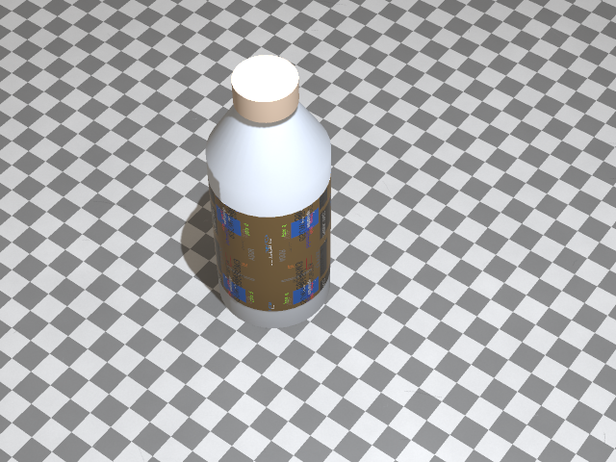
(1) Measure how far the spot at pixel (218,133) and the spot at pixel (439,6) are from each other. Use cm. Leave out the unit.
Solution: 28.1
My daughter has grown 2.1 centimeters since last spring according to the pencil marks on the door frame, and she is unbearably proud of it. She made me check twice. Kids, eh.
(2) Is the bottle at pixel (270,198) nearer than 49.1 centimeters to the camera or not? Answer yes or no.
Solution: no
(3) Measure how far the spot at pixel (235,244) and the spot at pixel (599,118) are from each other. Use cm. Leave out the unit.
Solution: 26
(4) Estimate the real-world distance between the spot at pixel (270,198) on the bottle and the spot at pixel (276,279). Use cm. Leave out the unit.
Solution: 6.1
